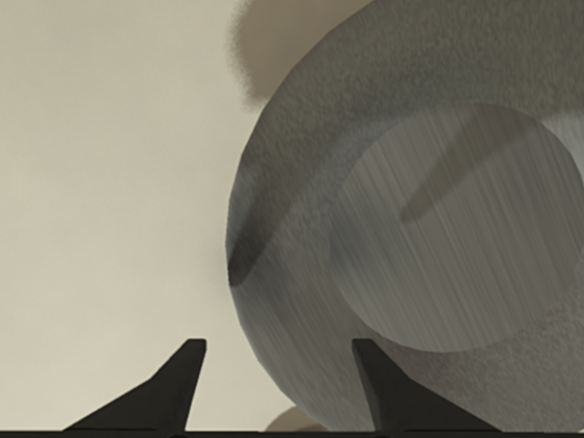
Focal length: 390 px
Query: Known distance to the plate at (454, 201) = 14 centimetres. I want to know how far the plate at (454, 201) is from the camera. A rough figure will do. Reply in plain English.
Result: The camera sees the plate at (454, 201) at a depth of 14 centimetres.
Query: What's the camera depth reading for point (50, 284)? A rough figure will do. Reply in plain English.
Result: Measured from the camera, point (50, 284) is 14 centimetres away.
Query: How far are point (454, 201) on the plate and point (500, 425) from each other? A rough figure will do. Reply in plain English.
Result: The segment joining point (454, 201) on the plate and point (500, 425) has a length of 8 centimetres.
